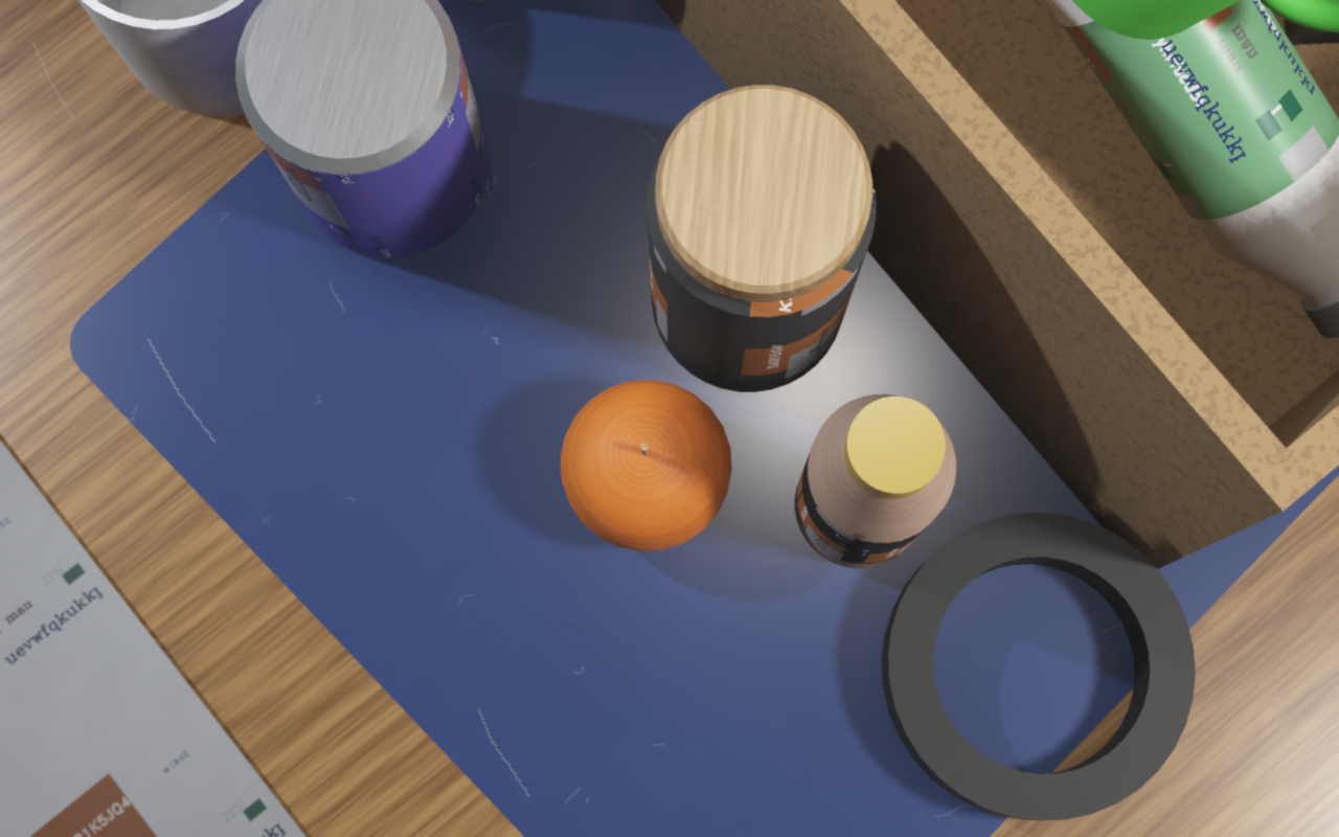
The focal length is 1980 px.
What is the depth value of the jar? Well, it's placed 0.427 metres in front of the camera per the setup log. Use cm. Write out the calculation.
Distance = 42.7 cm (from the question)
No estimate is needed, so the answer is 42.7 cm.
